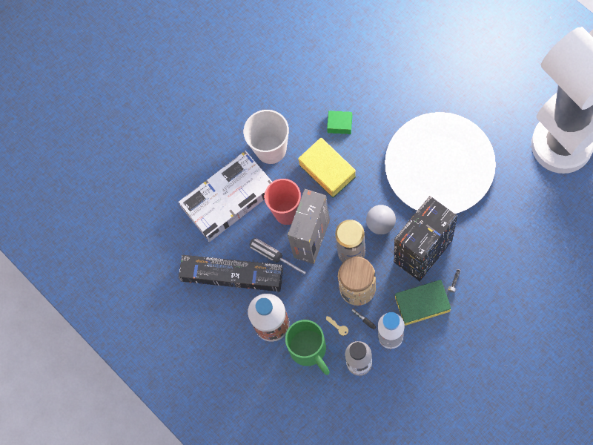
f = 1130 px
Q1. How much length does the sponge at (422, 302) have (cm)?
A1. Roughly 9 cm

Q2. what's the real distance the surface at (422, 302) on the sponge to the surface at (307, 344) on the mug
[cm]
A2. Roughly 23 cm

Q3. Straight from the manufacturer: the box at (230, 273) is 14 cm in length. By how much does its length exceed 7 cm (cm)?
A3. 7 cm

